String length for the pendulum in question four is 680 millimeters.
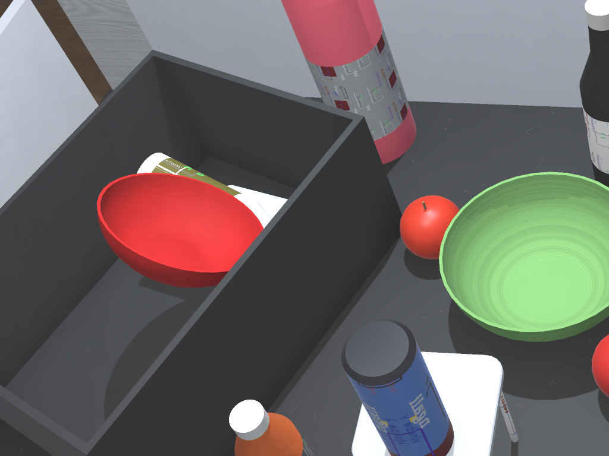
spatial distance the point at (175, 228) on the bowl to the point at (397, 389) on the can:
404 millimeters
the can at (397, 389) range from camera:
713 millimeters
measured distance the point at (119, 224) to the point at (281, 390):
227 millimeters
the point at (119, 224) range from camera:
1011 millimeters
